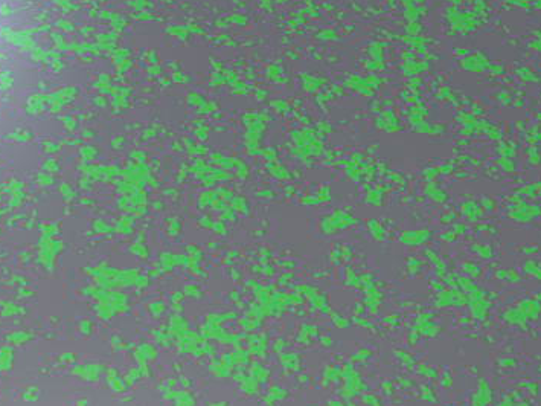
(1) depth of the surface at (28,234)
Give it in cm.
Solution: It's 37.9 centimeters away.
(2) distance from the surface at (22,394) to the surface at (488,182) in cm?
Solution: About 20.6 centimeters, straight-line.
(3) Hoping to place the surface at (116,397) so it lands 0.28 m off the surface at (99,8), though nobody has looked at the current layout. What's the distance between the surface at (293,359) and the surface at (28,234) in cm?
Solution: 10.4 centimeters
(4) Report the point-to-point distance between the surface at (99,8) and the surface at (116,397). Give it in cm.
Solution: Approximately 17.9 centimeters.
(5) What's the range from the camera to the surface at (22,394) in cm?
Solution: It's 34.4 centimeters away.
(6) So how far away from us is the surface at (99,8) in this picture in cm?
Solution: 45.1 centimeters, roughly.
